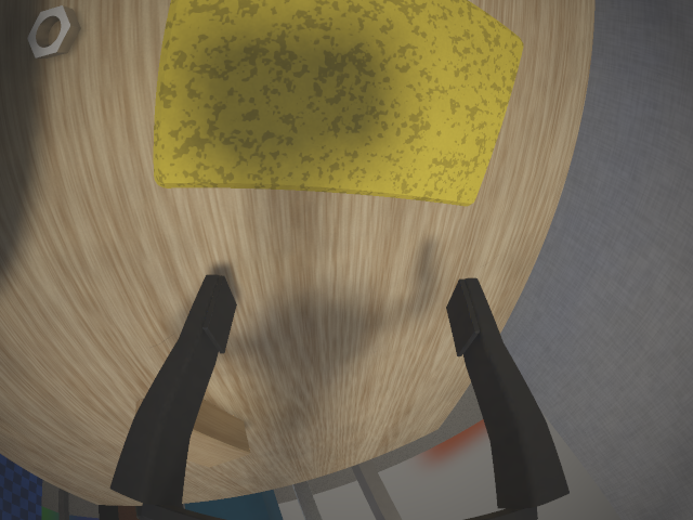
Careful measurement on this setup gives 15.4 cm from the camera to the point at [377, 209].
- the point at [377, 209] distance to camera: 15.4 cm
